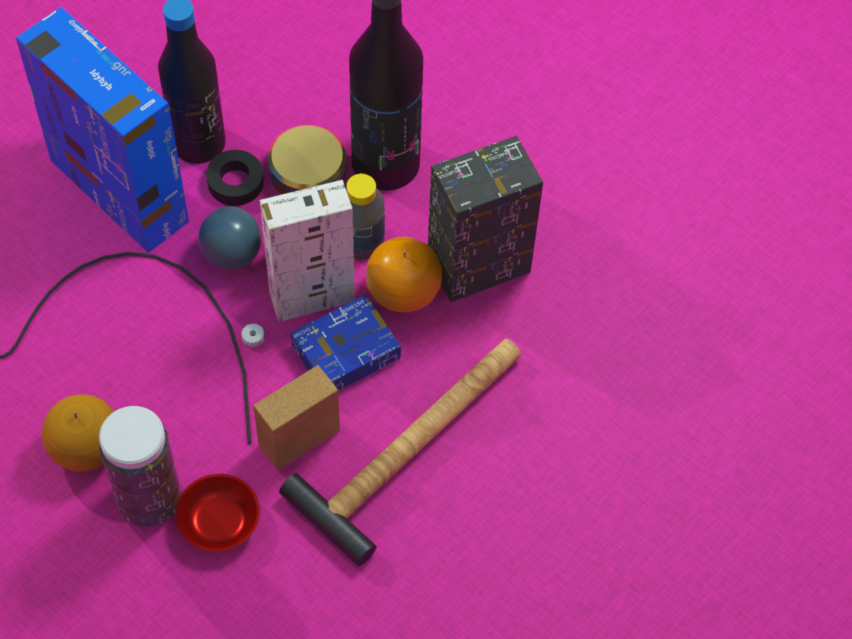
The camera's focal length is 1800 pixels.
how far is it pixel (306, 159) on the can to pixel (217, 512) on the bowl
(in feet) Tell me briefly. Straight line: 1.3 ft.
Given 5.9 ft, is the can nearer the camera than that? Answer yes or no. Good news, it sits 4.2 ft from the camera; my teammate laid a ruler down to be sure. Yes.
